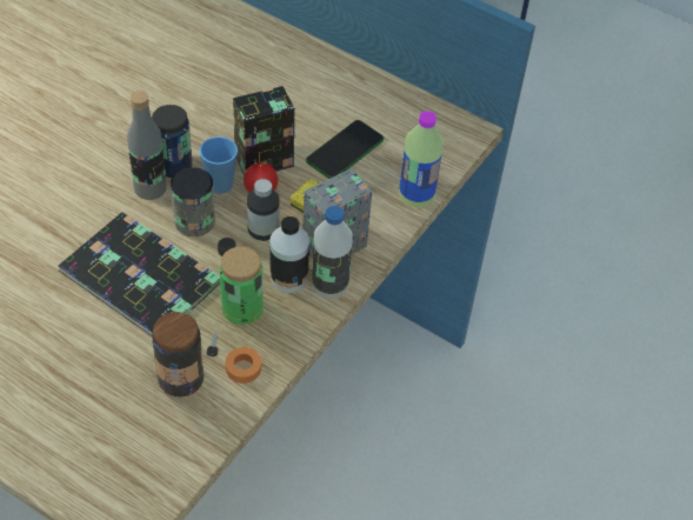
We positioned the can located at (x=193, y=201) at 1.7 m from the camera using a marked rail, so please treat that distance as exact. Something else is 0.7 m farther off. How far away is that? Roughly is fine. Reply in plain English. Going by the figure you gave, it's 2.4 m.
